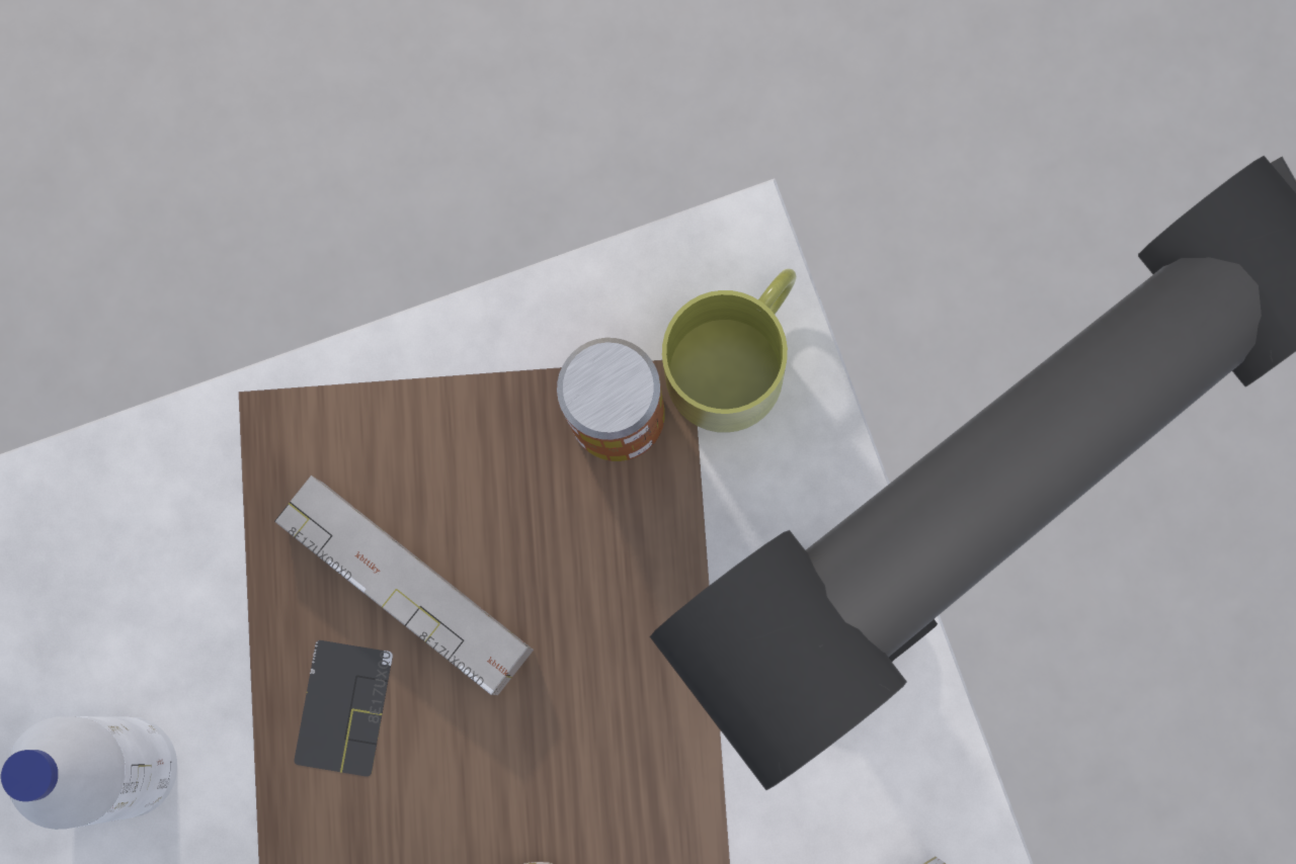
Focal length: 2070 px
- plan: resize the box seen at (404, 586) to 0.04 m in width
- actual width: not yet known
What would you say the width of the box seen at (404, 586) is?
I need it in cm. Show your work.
Depth: about 138.1 cm
Opposite edges: (384, 609), (422, 562)
Size in the image = sqrt((422 - 384)^2 + (609 - 562)^2) = 60 px
Real size = depth * size in the image / focal length = 138.1 * 60 / 2070 = 4.0 cm
